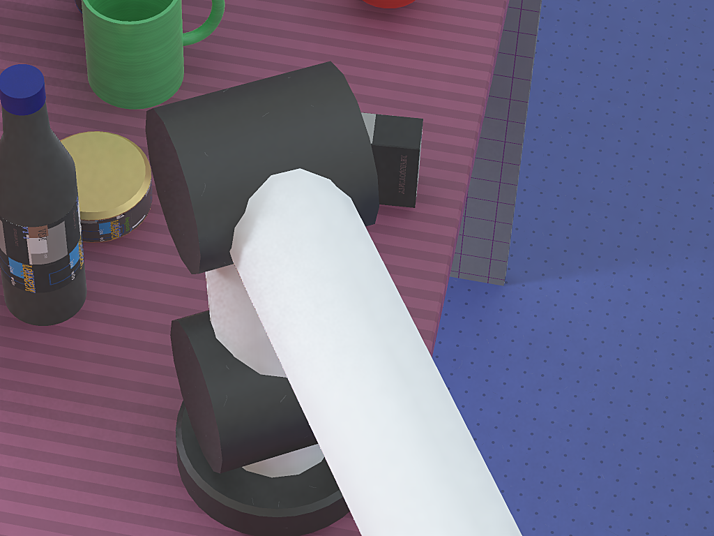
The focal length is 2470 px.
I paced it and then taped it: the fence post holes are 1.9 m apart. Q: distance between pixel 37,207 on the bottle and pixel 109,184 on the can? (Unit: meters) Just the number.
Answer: 0.15
